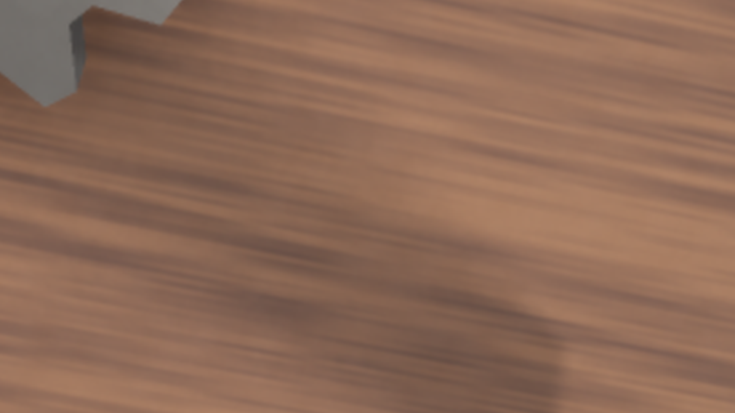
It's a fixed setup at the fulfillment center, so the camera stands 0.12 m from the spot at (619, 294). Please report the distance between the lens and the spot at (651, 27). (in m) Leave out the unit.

0.111

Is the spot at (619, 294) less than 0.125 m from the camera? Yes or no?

yes

